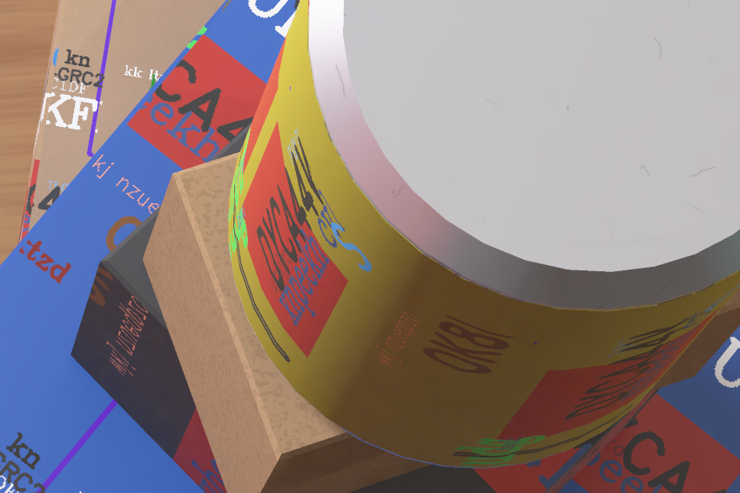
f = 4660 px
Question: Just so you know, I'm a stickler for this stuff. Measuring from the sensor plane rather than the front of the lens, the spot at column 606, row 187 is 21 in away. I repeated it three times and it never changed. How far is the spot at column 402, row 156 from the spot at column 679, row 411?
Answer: Straight line: 8.6 in.

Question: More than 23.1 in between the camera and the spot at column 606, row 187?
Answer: no

